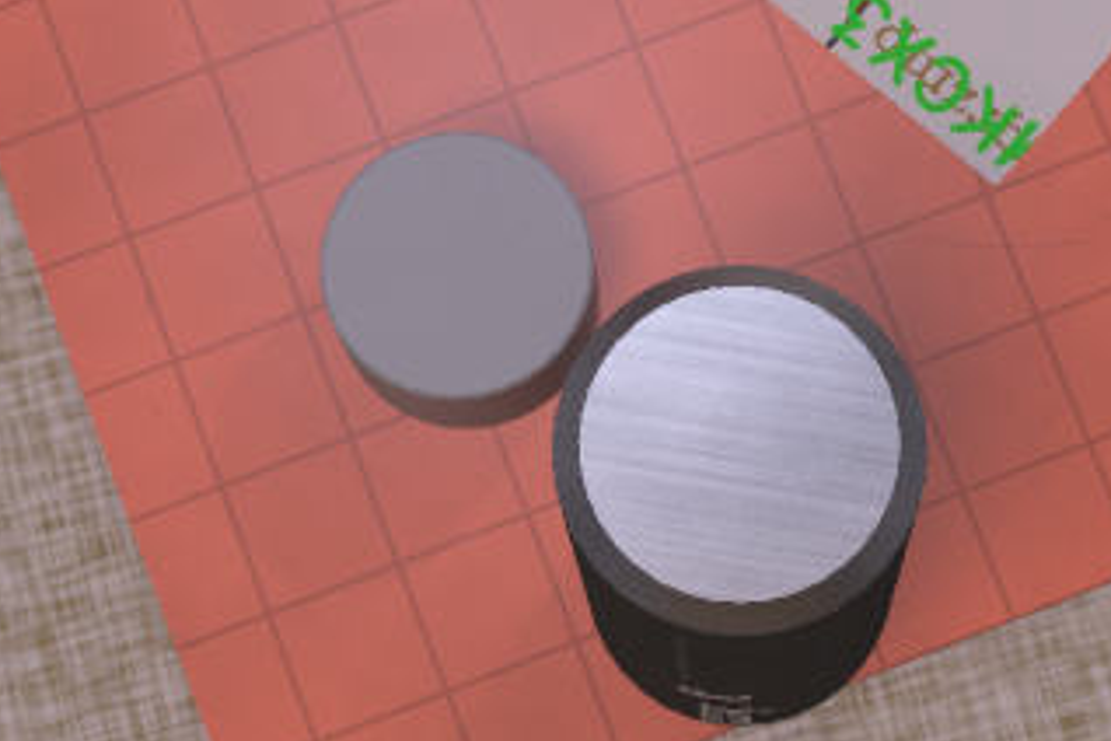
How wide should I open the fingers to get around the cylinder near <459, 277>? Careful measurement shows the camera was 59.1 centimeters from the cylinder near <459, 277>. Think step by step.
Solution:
Depth ≈ 59.1 cm, as given
Endpoints: (345, 338), (585, 218)
Size in pixels = sqrt((585 - 345)^2 + (338 - 218)^2) = 268 px
Focal length ≈ 3890 px
True size = depth * size in pixels / focal length = 59.1 * 268 / 3890 = 4.1 cm
